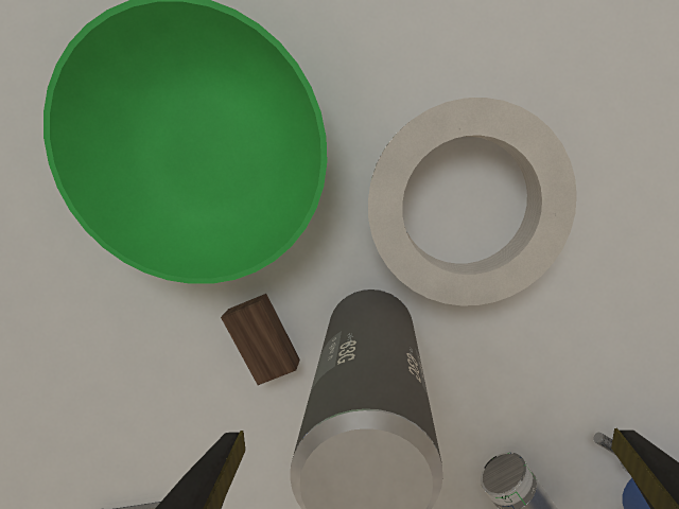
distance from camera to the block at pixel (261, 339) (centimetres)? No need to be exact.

Close to 26 cm.

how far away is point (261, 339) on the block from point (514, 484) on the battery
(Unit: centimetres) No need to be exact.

18 cm or so.

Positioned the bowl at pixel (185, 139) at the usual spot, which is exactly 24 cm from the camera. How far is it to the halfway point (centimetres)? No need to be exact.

Going by the figure you gave, it's 12 cm.

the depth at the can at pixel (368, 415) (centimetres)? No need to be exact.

13 cm.

